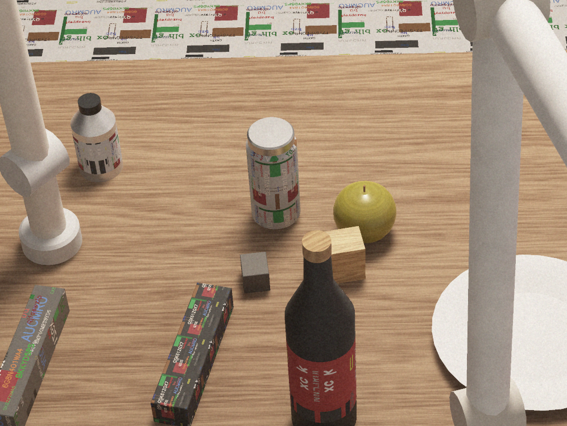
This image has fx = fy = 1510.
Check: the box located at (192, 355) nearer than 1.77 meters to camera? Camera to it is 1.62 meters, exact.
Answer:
Yes.
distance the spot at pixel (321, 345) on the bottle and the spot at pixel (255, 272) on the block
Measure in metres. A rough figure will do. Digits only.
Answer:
0.26
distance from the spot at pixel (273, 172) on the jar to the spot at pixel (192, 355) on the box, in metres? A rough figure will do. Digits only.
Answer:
0.24
